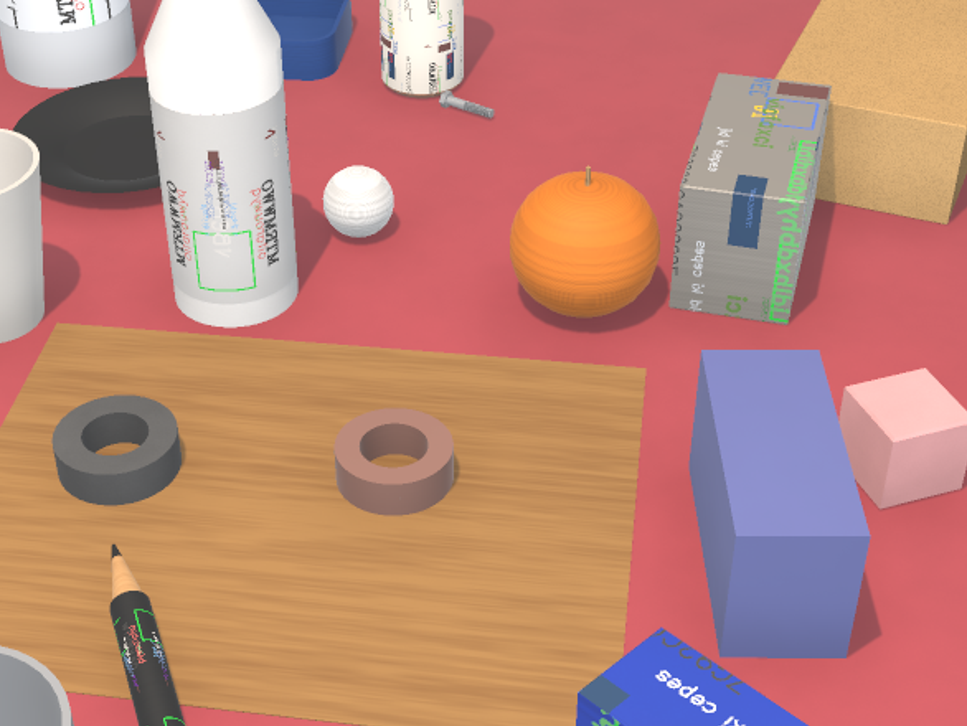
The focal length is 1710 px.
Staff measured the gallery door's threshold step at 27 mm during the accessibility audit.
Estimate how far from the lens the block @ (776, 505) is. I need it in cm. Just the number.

67.9

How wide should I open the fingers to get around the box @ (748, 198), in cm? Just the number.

6.5

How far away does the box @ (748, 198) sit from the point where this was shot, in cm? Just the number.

85

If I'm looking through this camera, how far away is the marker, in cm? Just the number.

68.5

